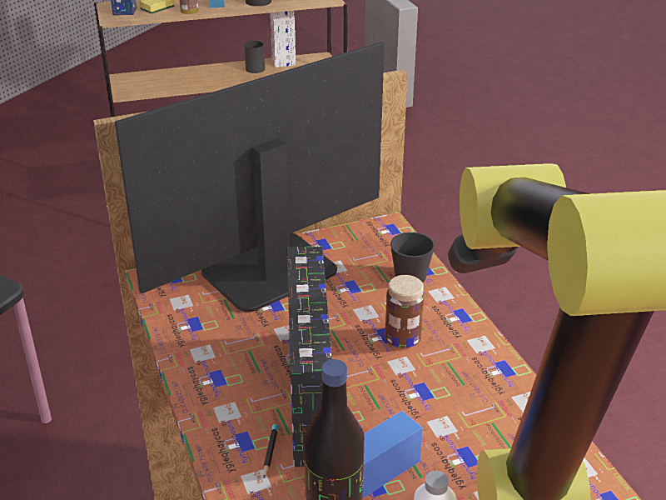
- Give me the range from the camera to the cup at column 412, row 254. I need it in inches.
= 69.5
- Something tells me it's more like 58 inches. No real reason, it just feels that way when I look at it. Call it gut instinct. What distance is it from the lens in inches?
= 69.5
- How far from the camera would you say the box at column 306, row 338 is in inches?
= 52.1
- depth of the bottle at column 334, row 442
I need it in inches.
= 44.6
